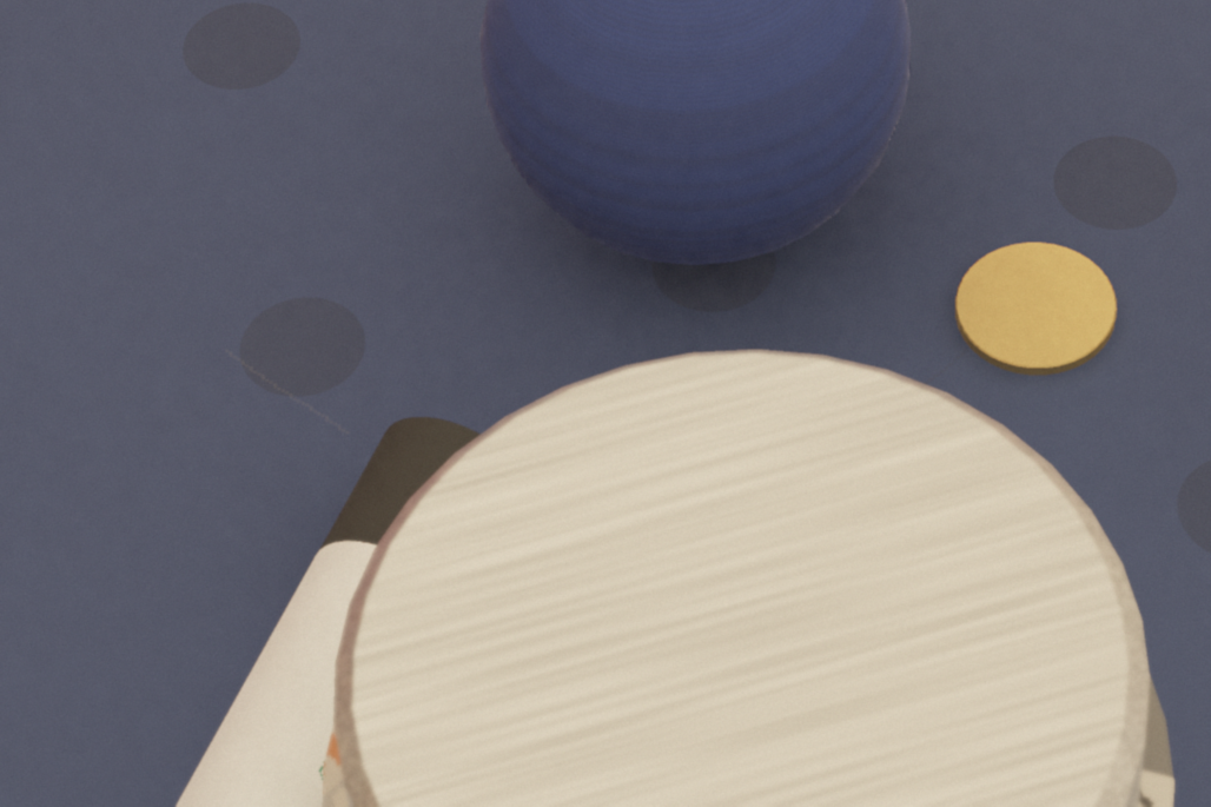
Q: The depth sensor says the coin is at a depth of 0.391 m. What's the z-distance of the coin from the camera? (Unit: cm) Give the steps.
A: Distance from the camera: about 39.1 cm (as stated)
No estimate is needed, so the answer is 39.1 cm.
